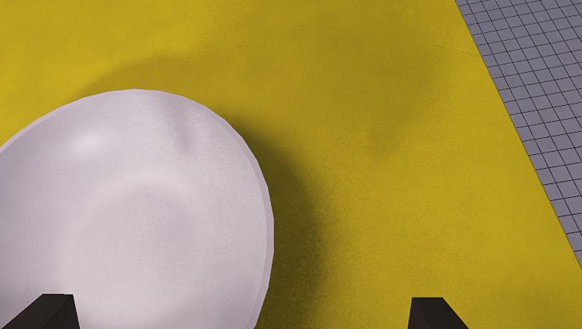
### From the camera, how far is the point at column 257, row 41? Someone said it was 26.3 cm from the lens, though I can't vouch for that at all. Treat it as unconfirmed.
22.7 cm.

